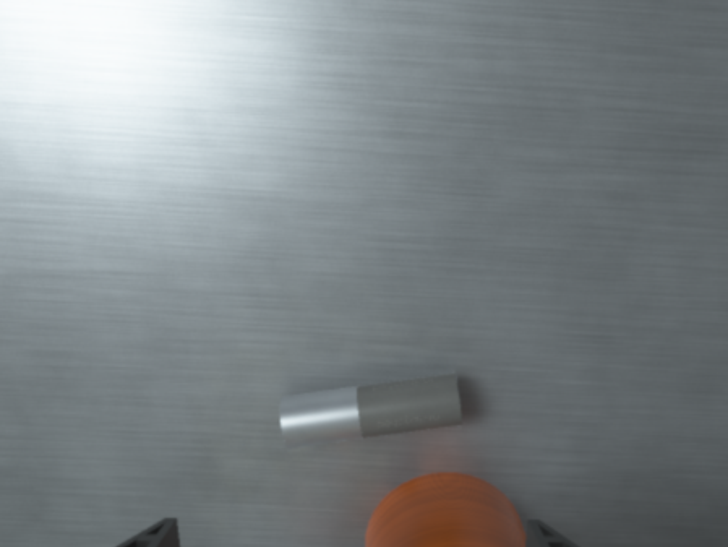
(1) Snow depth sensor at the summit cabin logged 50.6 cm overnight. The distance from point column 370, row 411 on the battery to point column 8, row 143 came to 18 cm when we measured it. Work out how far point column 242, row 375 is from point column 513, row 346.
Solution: 12.1 cm.
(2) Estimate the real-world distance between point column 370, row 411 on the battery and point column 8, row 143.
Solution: 18 cm.
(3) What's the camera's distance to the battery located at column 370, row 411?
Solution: 25.7 cm.
